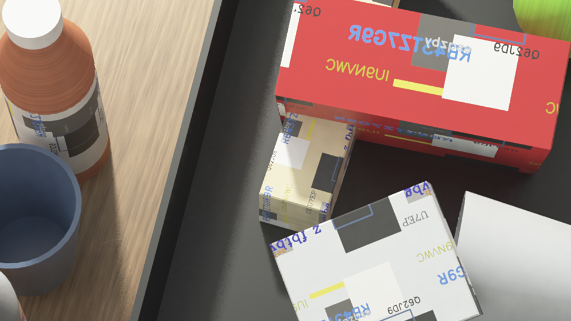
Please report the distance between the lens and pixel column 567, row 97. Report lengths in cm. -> About 103.7 cm.
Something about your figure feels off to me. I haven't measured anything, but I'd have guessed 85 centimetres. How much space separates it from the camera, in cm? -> It's roughly 103.7 cm from the lens.
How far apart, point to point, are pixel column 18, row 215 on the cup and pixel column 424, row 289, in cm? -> Straight line: 26.1 cm.
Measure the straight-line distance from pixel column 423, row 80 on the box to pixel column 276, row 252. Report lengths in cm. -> Around 13.2 cm.
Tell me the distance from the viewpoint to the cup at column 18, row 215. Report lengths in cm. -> 99.5 cm.
